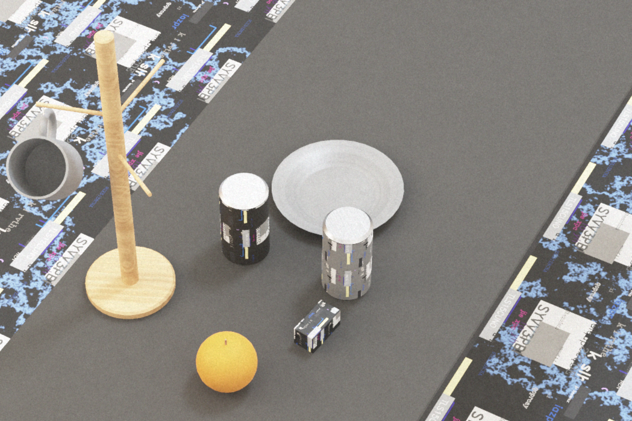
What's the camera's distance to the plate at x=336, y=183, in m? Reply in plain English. I'd say 2.61 metres.
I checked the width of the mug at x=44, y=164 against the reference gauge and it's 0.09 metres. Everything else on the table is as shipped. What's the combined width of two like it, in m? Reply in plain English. That would be 0.18 metres.
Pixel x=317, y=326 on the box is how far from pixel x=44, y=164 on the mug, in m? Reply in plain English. 0.42 metres
